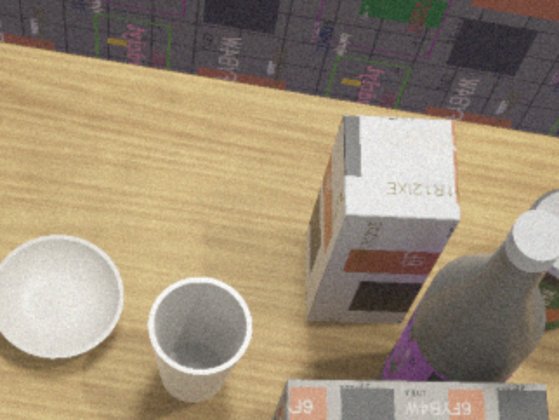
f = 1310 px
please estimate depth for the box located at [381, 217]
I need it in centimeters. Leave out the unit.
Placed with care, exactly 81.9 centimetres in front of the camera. 81.9
